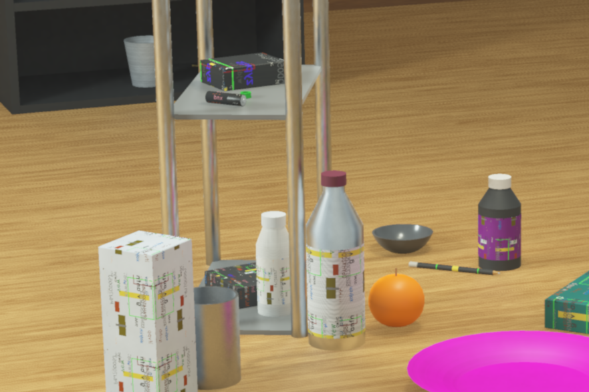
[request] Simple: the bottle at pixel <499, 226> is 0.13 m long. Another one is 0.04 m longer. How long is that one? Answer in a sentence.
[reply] That would be 0.17 m.
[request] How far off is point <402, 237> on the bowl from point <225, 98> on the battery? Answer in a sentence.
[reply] It comes to 0.5 m.
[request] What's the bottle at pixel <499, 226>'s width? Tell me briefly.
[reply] 0.06 m wide.
